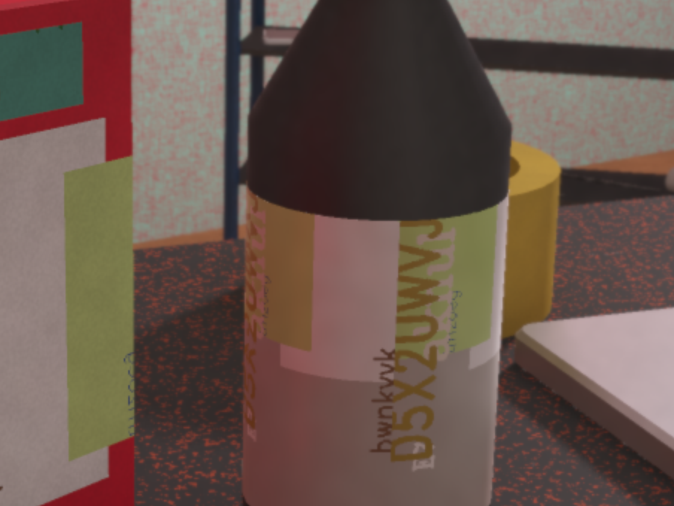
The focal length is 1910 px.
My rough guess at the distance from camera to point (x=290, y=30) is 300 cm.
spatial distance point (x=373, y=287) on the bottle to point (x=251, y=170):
4.1 cm.
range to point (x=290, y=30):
258.7 cm.
